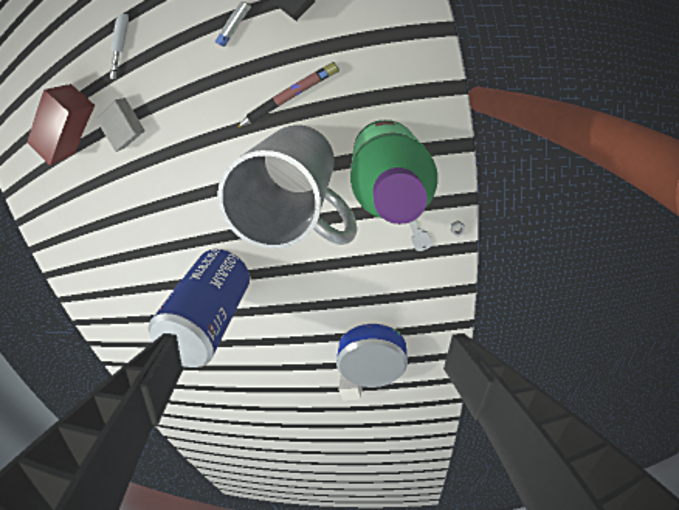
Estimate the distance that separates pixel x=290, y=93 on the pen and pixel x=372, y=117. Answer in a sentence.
I'd say 2.9 inches.
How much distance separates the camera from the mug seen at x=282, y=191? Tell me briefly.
Estimated at 11.9 inches.
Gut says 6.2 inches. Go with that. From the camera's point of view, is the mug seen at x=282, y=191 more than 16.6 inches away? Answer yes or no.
No.
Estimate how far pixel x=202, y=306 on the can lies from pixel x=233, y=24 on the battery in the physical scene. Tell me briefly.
Roughly 9.8 inches.
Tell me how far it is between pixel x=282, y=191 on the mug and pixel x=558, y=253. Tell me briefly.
Estimated: 57.1 inches.
